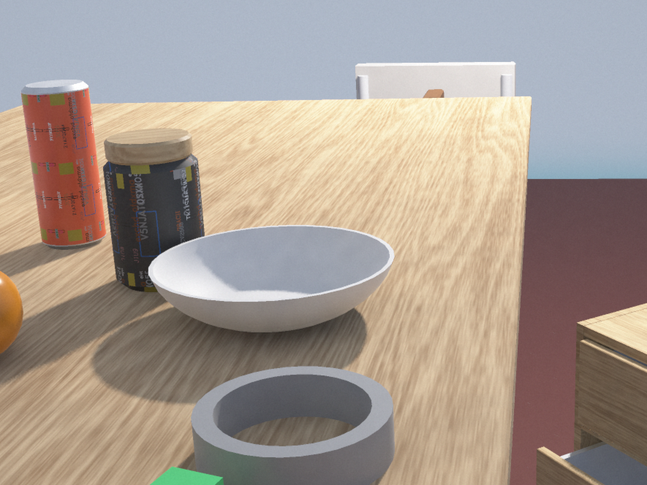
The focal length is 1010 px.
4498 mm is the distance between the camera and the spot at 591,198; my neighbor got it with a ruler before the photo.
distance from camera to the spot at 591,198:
4498 mm
